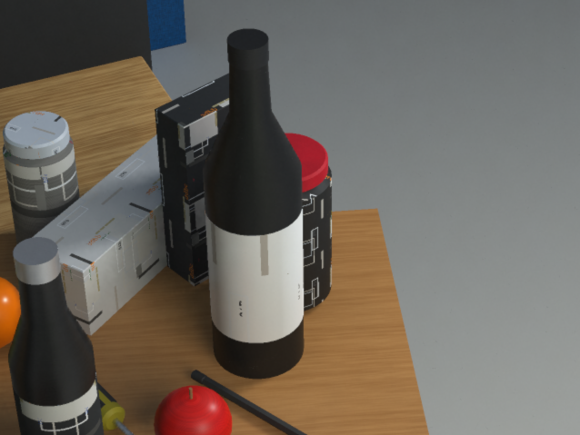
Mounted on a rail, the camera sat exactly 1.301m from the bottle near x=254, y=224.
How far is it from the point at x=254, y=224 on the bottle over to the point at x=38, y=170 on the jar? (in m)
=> 0.274 m
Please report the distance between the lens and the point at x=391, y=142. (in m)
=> 3.253 m
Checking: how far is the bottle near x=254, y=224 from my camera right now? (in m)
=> 1.301 m
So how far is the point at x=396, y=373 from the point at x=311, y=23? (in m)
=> 2.31 m
